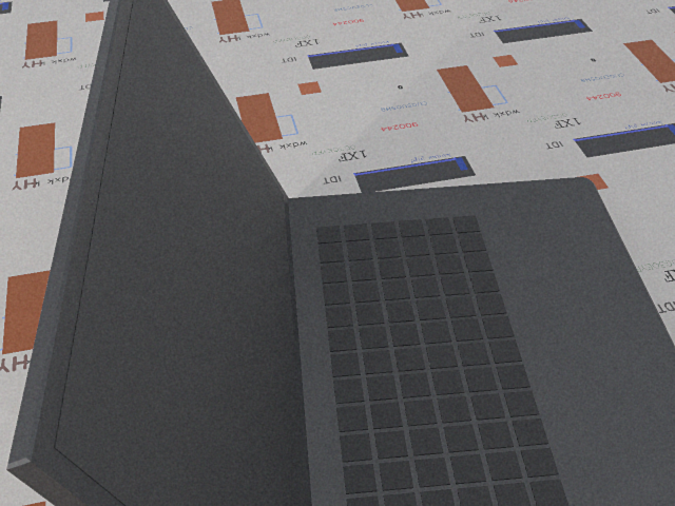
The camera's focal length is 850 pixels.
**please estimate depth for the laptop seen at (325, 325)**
0.519 metres.

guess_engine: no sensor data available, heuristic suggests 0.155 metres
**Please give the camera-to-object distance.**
0.519 metres.

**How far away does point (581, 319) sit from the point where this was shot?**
0.519 metres.

